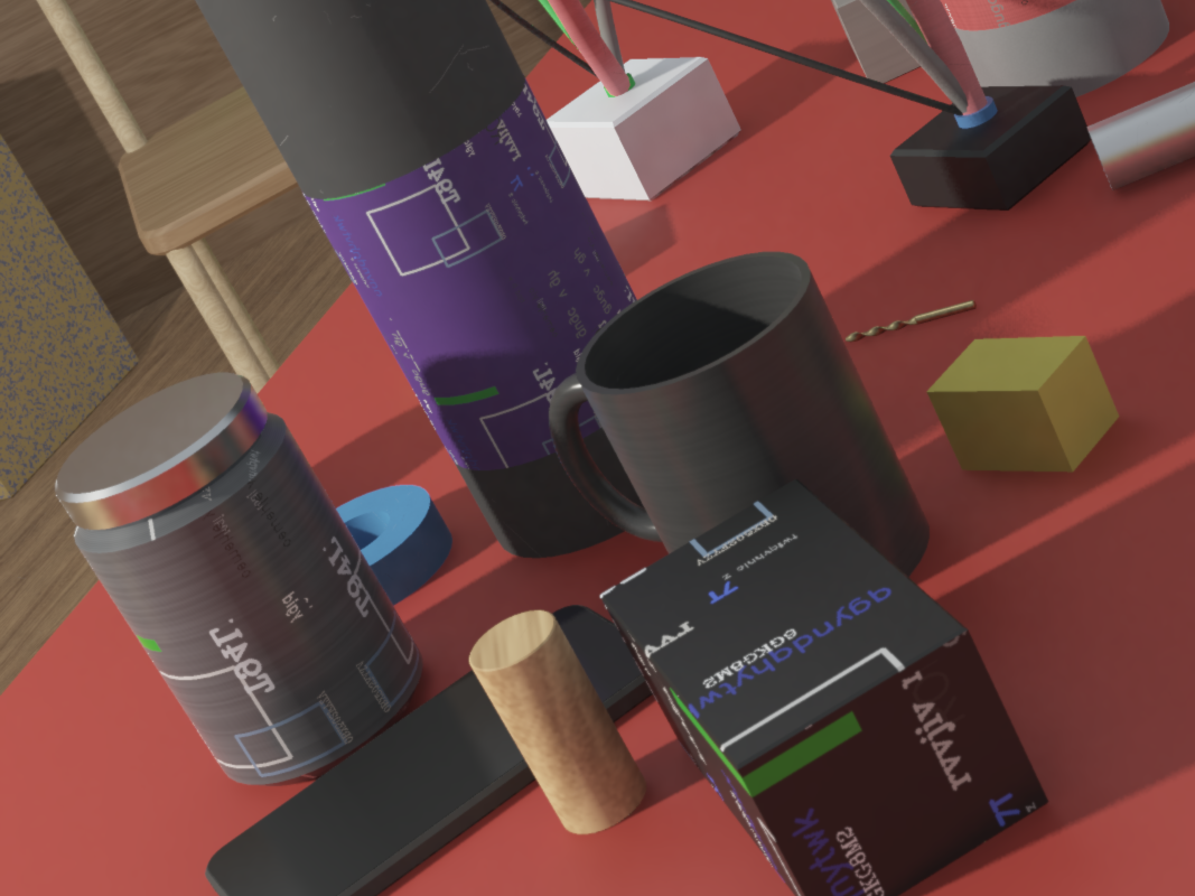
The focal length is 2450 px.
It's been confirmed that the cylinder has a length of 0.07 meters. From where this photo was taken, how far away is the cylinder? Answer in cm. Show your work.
Physical size = 7.0 cm (your figure)
Opposite edges: (501, 621), (614, 824)
Apparent size = sqrt((614 - 501)**2 + (824 - 621)**2) = 232 px
Depth = focal length * physical size / apparent size = 2450 * 7.0 / 232 = 73.9 cm
